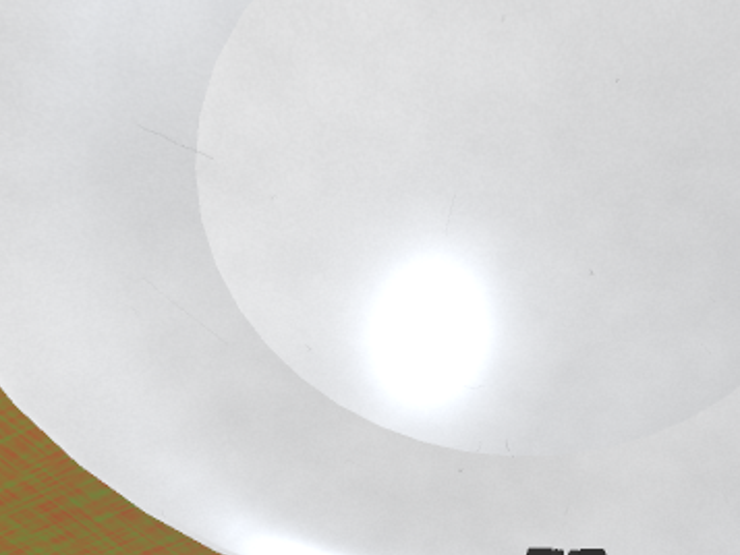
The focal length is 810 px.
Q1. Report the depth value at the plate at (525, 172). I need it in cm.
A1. 17 cm

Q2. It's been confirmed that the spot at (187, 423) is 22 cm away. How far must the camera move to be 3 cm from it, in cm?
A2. 19 cm

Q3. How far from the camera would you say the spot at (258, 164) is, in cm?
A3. 18.4 cm

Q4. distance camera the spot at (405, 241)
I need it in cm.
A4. 18.9 cm

